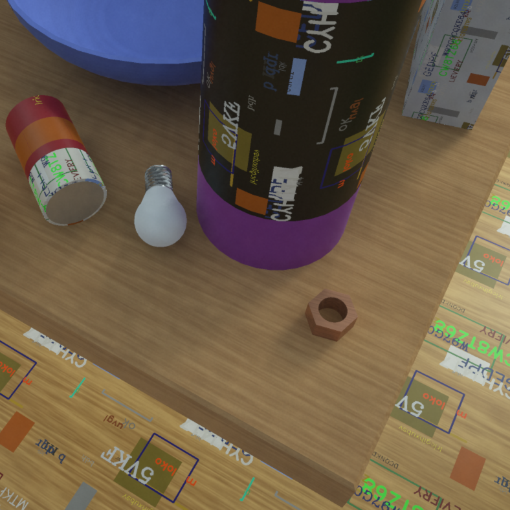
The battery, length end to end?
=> Somewhere around 68 mm.
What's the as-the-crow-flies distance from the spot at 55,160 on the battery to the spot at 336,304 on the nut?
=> Approximately 147 mm.
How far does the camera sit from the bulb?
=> 321 mm.
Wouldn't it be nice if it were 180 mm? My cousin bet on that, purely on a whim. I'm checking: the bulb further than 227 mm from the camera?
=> yes
